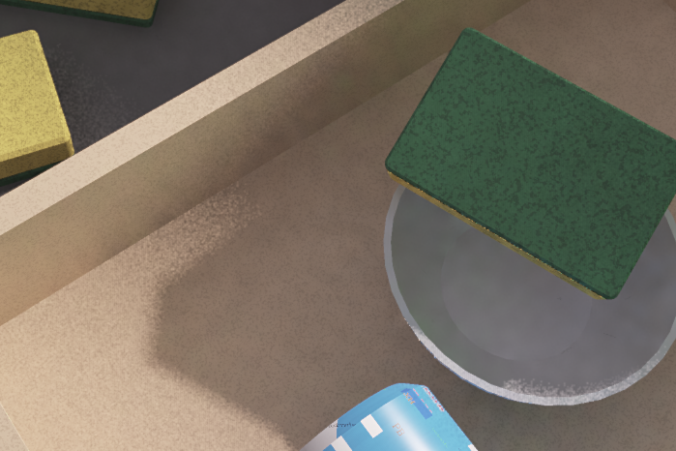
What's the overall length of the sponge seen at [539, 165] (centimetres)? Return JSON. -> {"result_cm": 9.9}
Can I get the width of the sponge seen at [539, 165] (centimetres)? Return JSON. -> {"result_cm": 6.6}
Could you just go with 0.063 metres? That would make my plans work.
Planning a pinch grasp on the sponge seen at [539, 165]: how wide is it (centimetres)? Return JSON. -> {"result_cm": 6.6}
